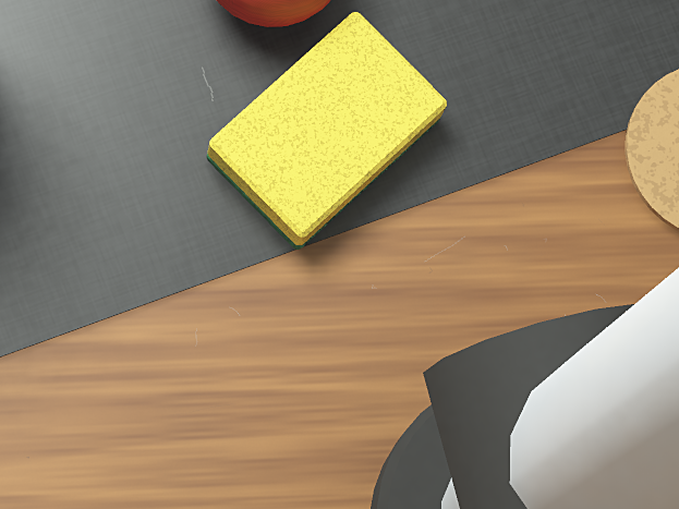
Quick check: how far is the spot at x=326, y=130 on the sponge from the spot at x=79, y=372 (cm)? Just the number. 15
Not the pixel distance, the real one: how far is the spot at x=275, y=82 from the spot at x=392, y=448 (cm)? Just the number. 17
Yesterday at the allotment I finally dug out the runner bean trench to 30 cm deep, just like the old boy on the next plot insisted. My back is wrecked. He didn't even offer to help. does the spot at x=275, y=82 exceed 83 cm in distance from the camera yes
